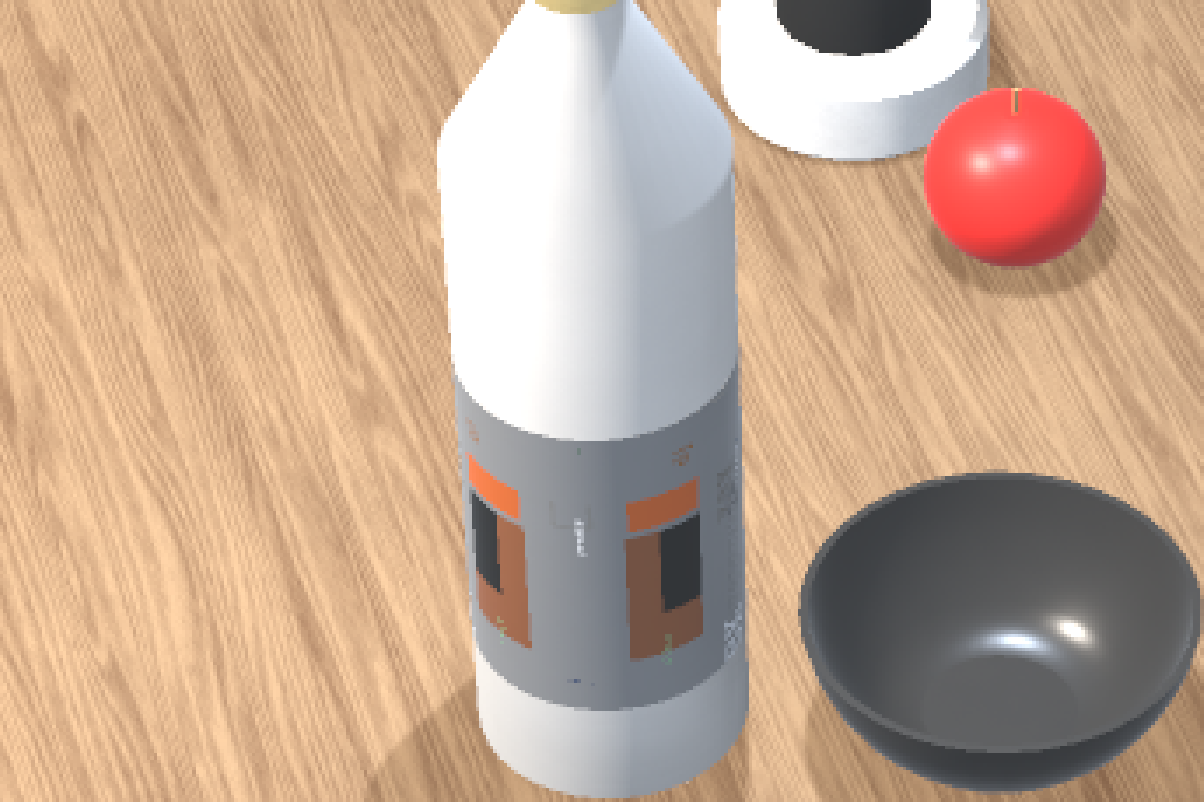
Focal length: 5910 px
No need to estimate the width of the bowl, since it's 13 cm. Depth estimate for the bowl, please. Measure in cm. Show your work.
True size = 13.0 cm, as given
Endpoints: (803, 633), (1198, 633)
Size in pixels = 1198 − 803 = 395 px
Depth = focal length × true size / size in pixels = 5910 × 13.0 / 395 = 194.5 cm
